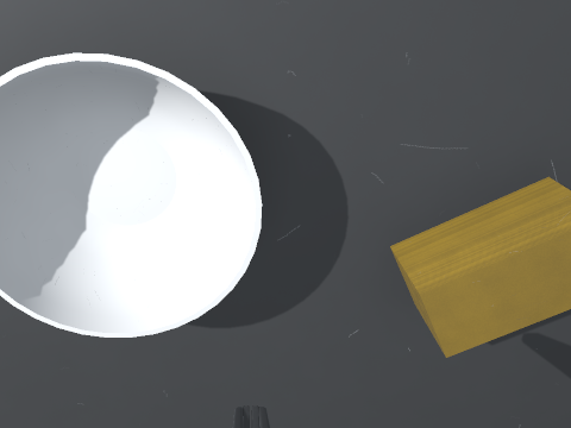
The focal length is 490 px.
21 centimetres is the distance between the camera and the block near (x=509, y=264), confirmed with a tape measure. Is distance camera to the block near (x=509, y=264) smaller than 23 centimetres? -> yes
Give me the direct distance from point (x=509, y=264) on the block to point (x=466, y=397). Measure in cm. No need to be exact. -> 13 centimetres
